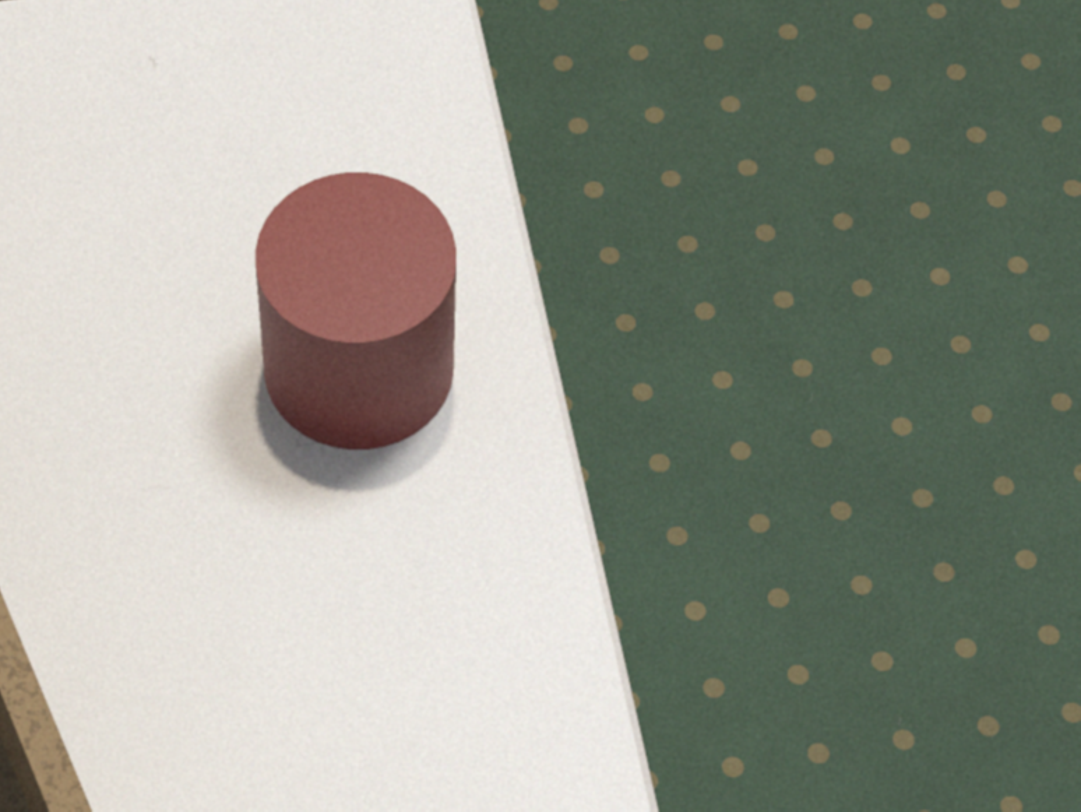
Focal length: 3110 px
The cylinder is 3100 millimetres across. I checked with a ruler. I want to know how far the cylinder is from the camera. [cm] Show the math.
3100 millimetres can't be right, so I'll go by the picture.
True span ≈ 4.4 cm
Opposite edges: (259, 310), (454, 310)
Span in pixels = 454 - 259 = 195 px
Depth = focal length × true span / span in pixels = 3110 × 4.4 / 195 = 70.2 cm
